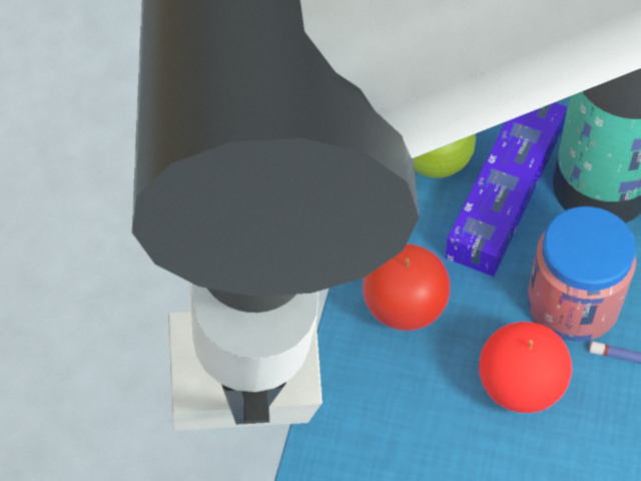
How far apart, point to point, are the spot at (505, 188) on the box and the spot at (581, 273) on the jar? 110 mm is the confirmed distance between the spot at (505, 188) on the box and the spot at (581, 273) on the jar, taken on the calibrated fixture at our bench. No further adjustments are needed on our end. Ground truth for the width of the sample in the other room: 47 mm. 110 mm.
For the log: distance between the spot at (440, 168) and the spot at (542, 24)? 526 mm.
